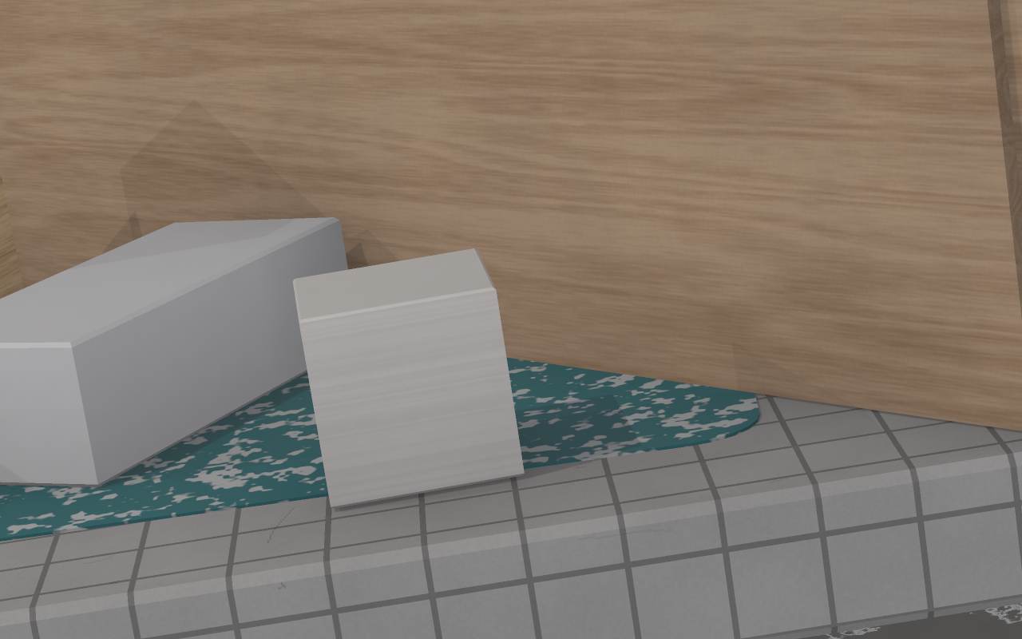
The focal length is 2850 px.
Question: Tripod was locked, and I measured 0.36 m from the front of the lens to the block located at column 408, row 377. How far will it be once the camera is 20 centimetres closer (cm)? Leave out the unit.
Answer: 16

